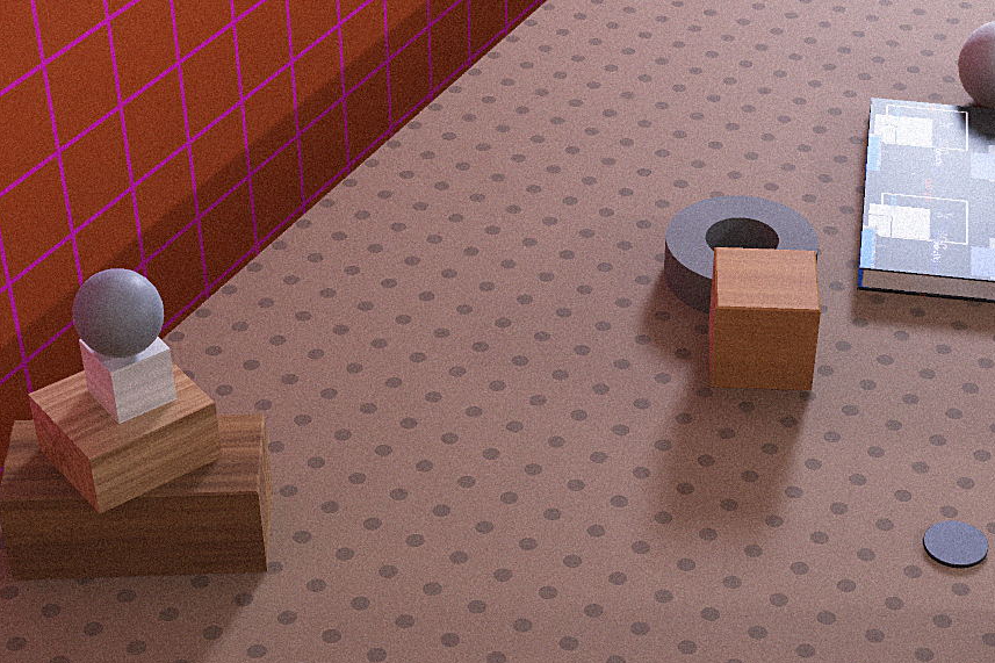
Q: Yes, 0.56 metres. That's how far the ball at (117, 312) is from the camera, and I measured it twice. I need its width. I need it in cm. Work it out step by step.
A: Depth ≈ 56.0 cm (given)
Edges: (72, 312), (163, 312)
Size in the image = 163 - 72 = 91 px
Focal length ≈ 2090 px
Real size = depth * size in the image / focal length = 56.0 * 91 / 2090 = 2.4 cm
